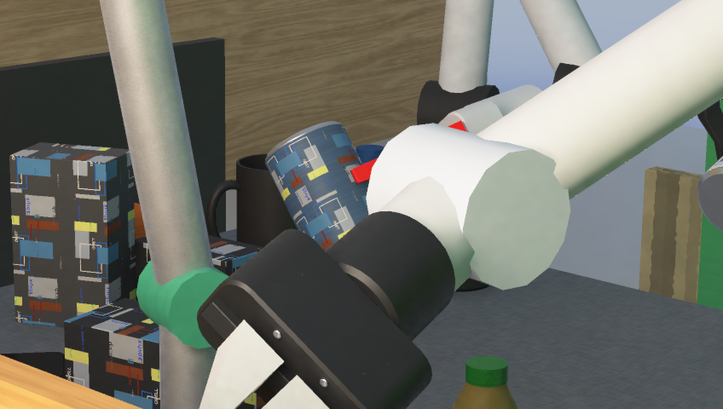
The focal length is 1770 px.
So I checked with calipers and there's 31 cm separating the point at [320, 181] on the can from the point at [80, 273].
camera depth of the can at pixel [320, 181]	148 cm
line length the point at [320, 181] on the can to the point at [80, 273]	31 cm
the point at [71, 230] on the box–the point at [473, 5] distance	46 cm
